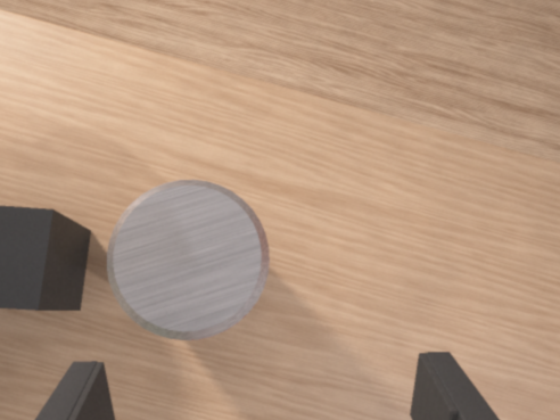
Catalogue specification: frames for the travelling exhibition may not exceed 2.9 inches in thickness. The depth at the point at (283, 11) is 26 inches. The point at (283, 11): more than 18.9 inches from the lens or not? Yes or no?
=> yes
